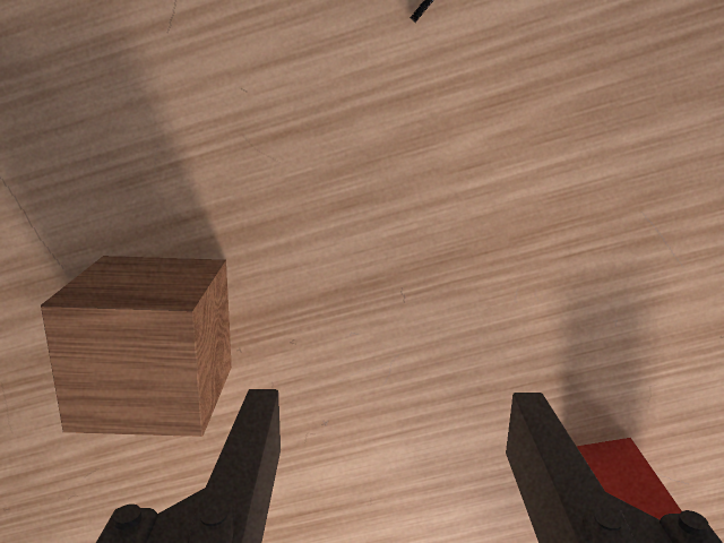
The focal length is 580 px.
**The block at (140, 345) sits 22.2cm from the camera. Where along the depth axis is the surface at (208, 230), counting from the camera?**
Roughly 26.5cm

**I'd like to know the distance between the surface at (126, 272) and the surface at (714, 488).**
Roughly 32.4cm

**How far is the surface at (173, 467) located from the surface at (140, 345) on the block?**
Roughly 12cm

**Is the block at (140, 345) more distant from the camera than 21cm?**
Yes

